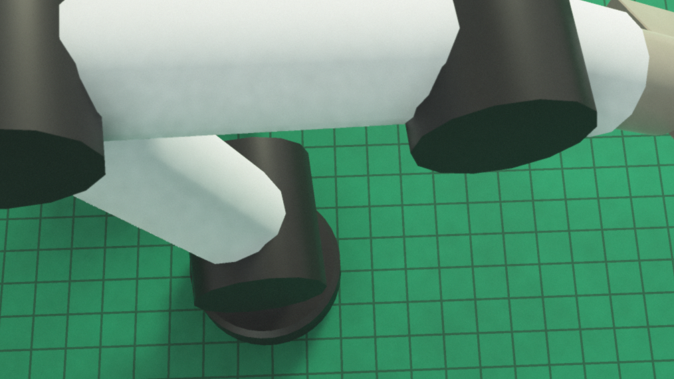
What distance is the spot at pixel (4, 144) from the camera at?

Roughly 33.7cm.

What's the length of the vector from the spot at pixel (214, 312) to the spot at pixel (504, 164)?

Roughly 29.3cm.

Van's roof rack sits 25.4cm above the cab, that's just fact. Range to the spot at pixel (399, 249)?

Roughly 72.3cm.

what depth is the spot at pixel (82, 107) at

Roughly 35cm.

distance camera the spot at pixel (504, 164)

Roughly 44.6cm.

